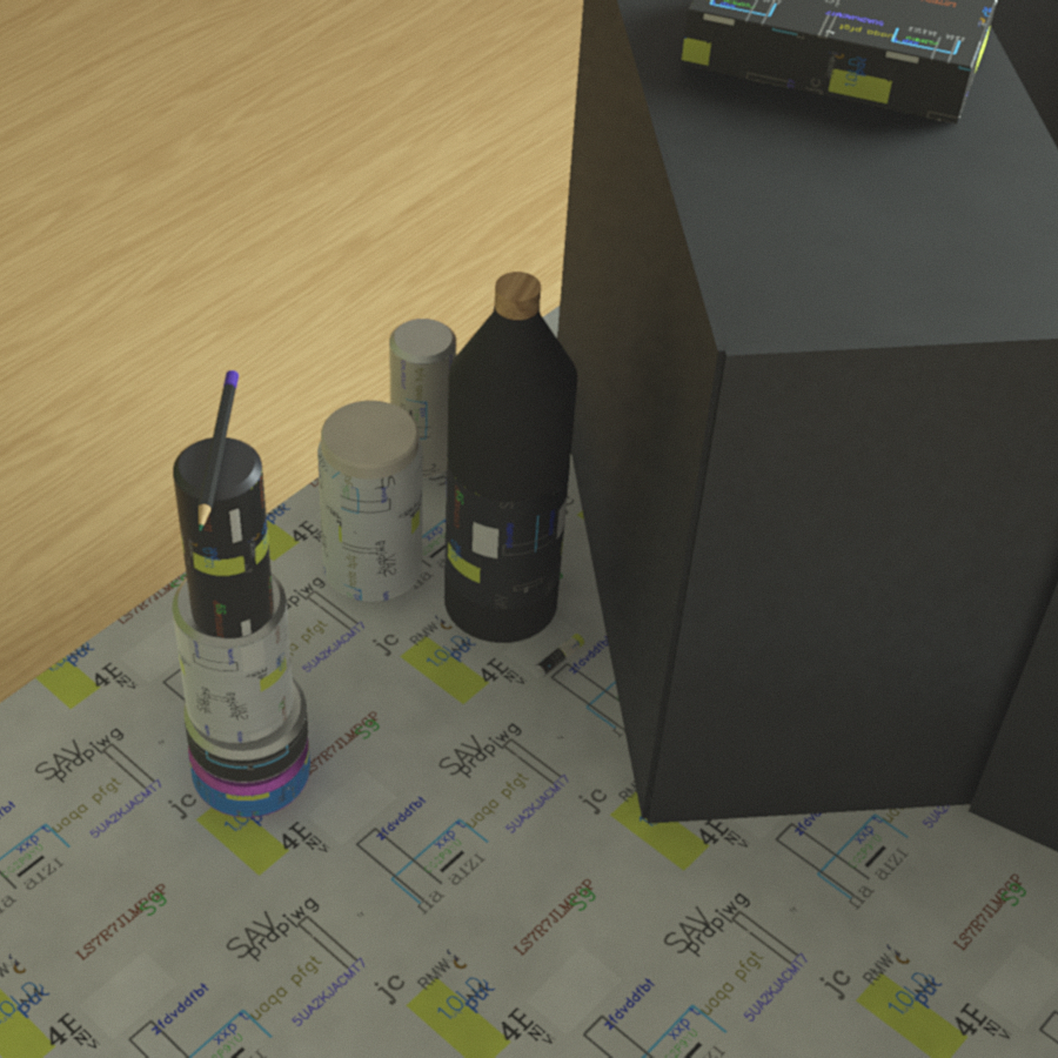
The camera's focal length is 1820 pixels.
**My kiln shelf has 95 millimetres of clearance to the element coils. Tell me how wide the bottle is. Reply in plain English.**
Somewhere near 86 millimetres.

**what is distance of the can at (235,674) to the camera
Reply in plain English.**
I'd estimate 1176 millimetres.

